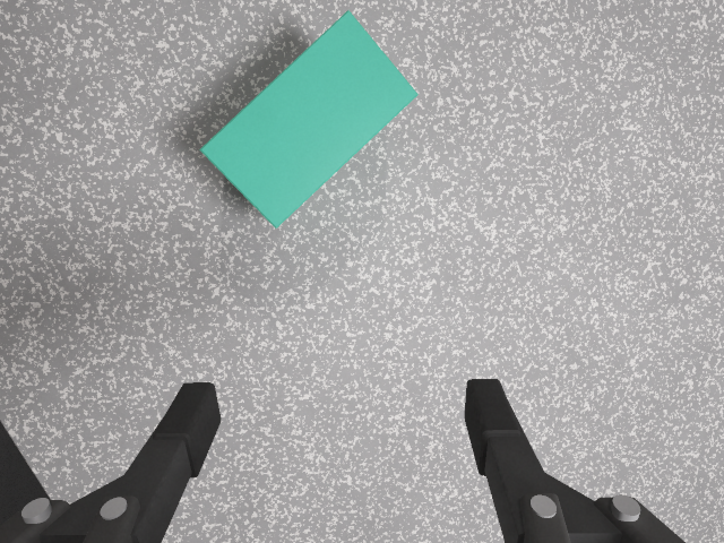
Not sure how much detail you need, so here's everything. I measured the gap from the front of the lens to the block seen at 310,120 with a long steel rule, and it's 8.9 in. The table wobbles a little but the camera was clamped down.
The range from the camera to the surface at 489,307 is 13.4 in.
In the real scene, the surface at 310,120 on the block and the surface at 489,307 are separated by 7.5 in, point to point.
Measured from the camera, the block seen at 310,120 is 8.9 in away.
